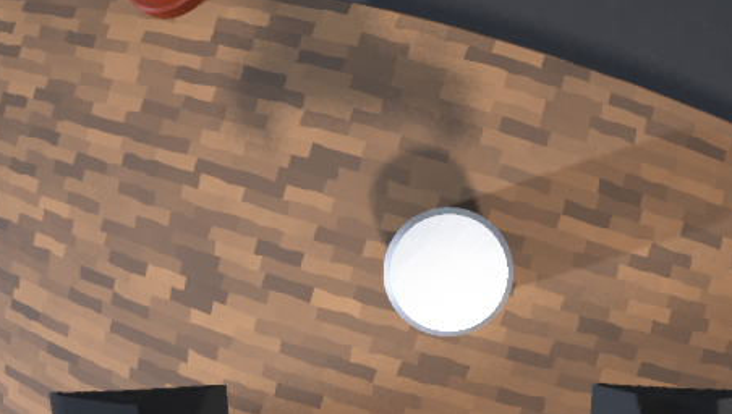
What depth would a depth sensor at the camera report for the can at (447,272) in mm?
Approx. 292 mm.

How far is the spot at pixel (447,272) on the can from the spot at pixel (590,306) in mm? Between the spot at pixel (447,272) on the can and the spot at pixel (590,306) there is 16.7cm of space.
167 mm.

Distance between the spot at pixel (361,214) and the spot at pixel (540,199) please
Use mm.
Approx. 139 mm.

